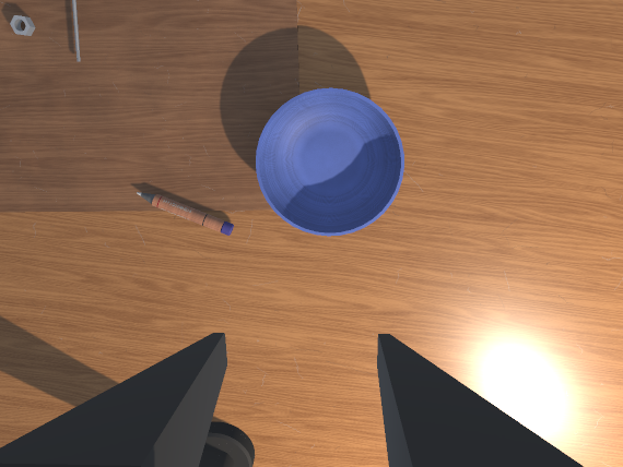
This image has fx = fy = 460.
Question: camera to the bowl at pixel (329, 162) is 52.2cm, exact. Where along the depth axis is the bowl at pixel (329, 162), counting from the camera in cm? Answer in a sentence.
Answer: In camera coordinates, the bowl at pixel (329, 162) has a depth of 52.2 centimetres.

